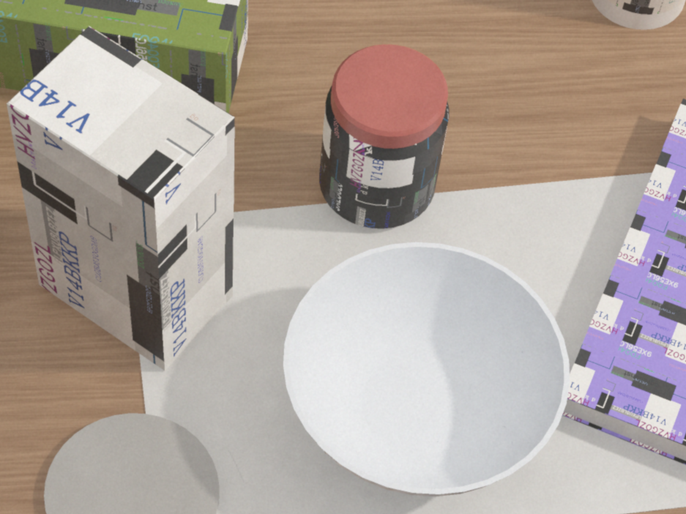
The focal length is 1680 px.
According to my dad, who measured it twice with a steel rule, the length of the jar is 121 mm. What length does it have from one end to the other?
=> 121 mm
